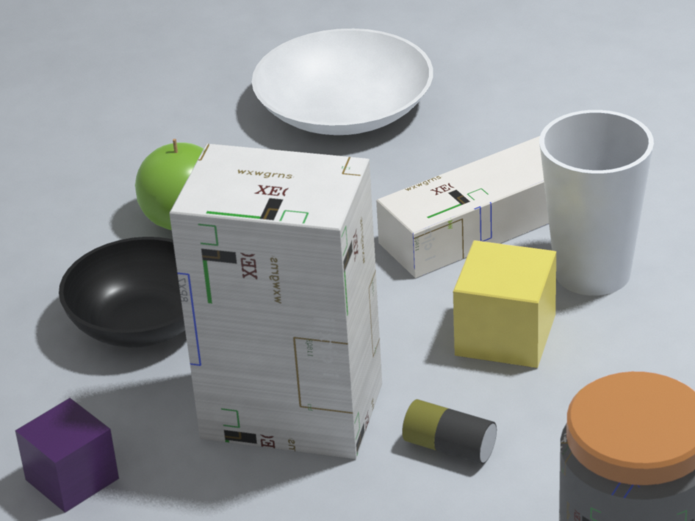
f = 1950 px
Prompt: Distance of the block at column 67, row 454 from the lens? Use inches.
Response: 43.7 in

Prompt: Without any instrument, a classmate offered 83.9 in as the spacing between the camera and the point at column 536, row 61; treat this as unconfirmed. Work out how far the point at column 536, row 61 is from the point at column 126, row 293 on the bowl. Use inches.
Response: 15.7 in

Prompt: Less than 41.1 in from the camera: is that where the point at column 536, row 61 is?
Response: Nope

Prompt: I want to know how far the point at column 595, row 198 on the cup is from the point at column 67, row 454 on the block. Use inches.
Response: 14.1 in

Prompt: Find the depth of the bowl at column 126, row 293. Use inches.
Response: 50.5 in

